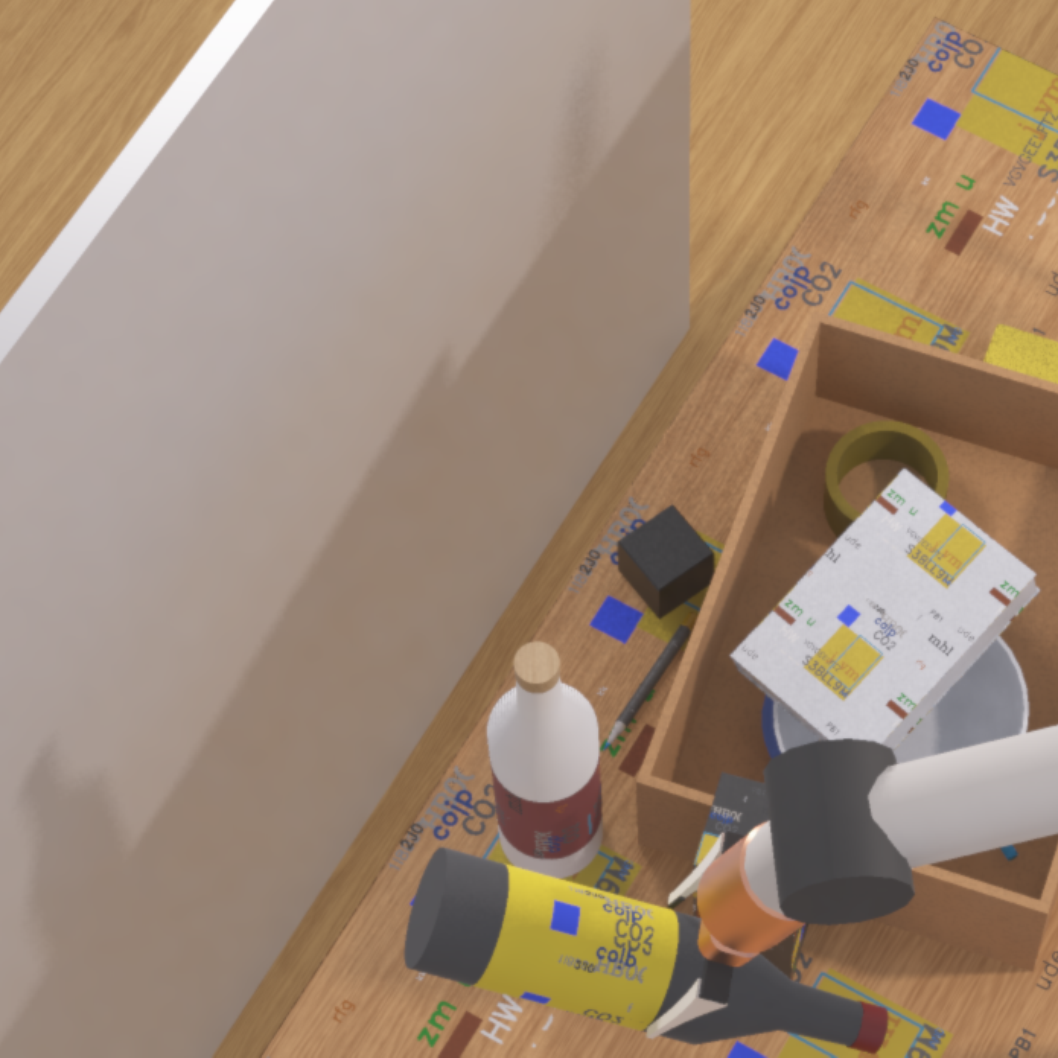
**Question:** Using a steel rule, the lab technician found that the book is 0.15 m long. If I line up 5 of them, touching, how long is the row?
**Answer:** 0.75 m

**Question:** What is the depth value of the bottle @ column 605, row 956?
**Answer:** 1.75 m

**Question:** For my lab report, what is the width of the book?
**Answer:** 0.11 m

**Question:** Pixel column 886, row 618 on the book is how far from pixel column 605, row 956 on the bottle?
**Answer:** 0.38 m

